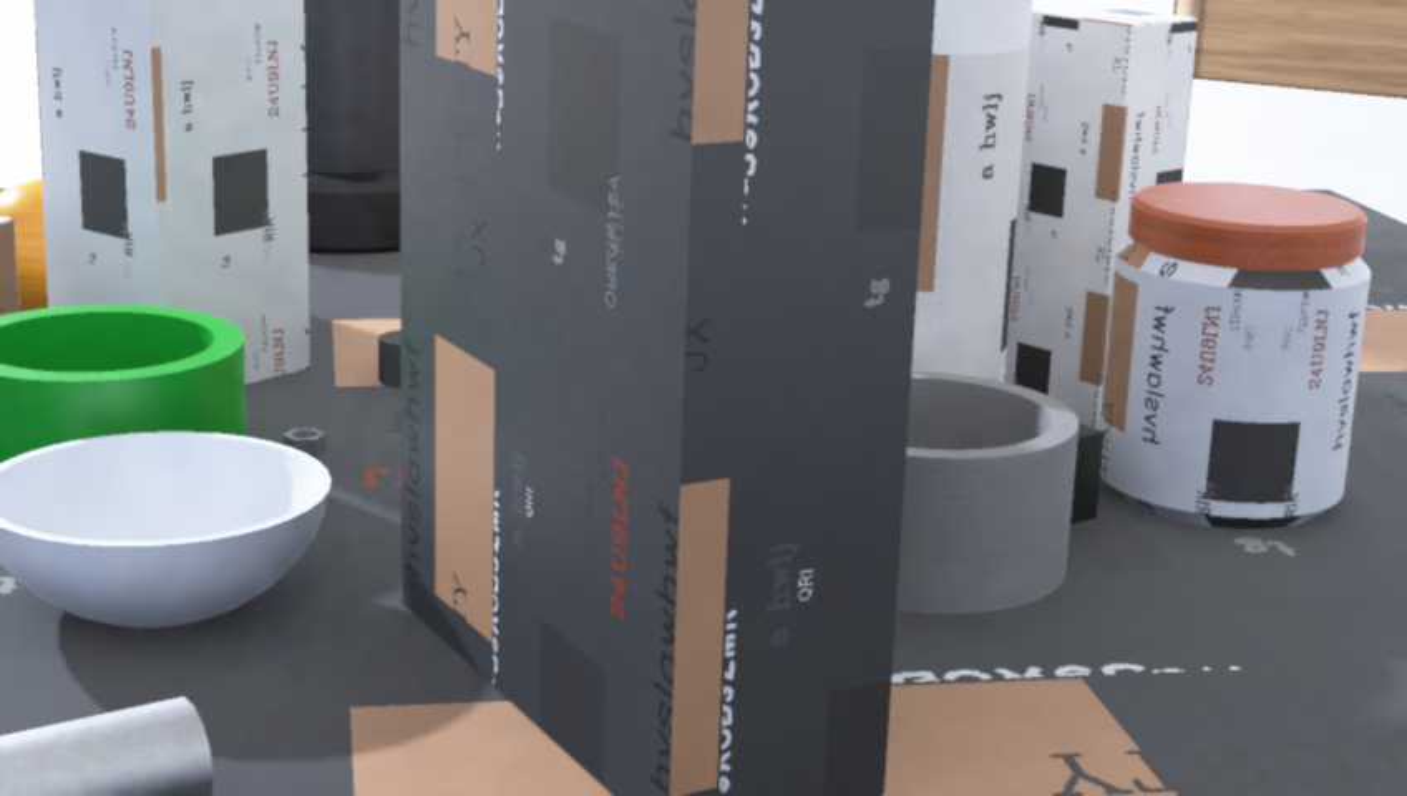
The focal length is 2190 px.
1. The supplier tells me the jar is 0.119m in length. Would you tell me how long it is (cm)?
11.9 cm
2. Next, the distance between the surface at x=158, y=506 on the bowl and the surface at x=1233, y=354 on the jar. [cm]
33.9 cm
